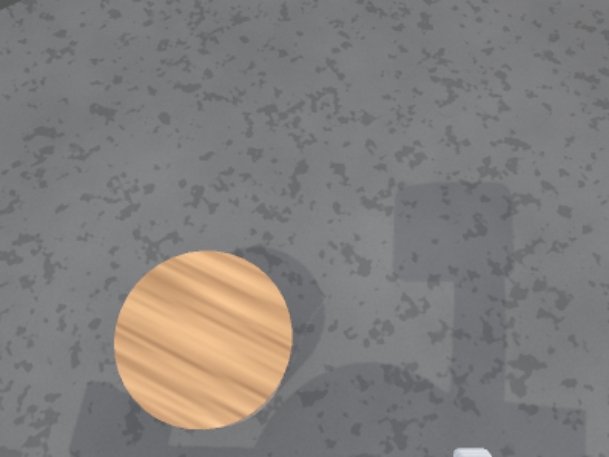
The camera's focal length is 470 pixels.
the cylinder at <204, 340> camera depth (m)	0.11
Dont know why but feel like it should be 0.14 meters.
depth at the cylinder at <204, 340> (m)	0.11
